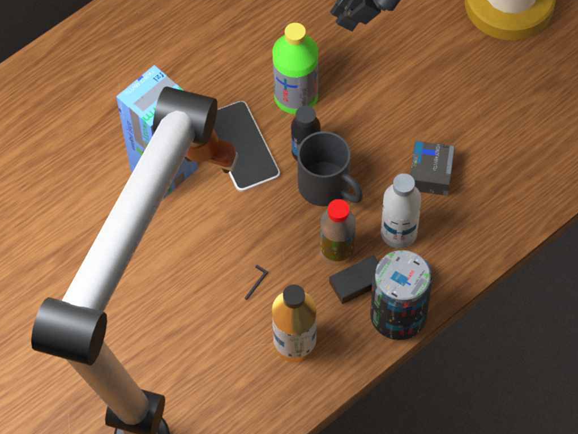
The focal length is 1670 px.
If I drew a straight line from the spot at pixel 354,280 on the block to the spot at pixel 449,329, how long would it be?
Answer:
About 1.01 m
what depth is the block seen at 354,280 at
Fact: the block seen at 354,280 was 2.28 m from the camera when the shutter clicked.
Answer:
2.28 m
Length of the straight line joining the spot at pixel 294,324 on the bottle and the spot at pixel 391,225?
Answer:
About 0.22 m
